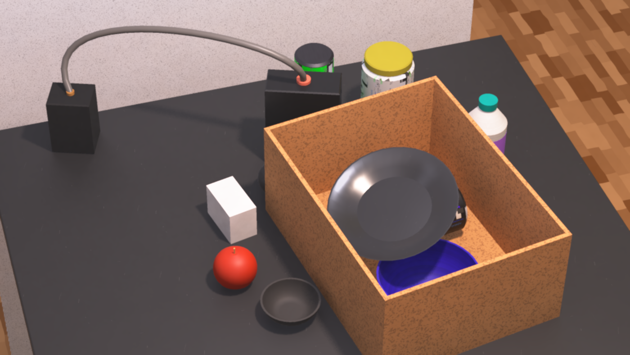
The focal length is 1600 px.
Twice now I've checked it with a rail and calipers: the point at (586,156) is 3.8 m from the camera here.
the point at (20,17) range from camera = 2.7 m.
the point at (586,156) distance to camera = 3.8 m.
